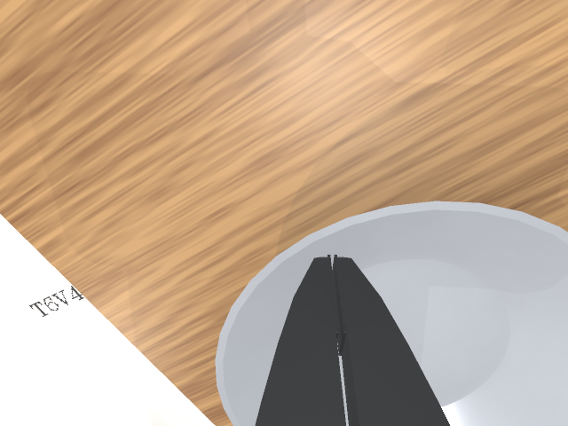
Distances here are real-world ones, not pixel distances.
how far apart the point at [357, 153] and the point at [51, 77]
approx. 4.2in
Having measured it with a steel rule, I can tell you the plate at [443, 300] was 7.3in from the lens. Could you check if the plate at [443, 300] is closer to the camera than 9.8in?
yes
